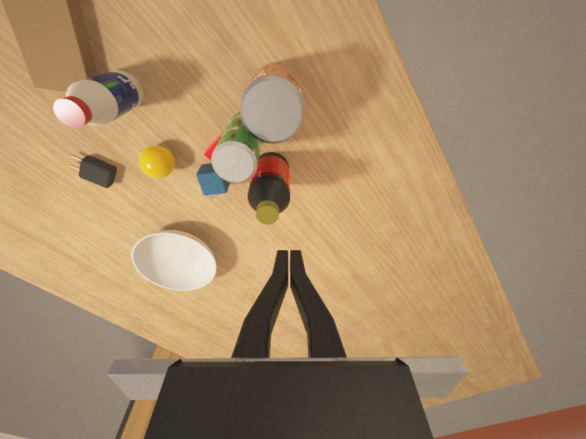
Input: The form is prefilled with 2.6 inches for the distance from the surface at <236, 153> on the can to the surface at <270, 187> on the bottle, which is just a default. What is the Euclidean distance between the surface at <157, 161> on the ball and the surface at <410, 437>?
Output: 16.9 inches
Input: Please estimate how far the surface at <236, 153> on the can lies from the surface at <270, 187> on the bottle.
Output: 2.9 inches
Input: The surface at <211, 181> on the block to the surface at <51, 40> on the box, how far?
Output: 9.8 inches
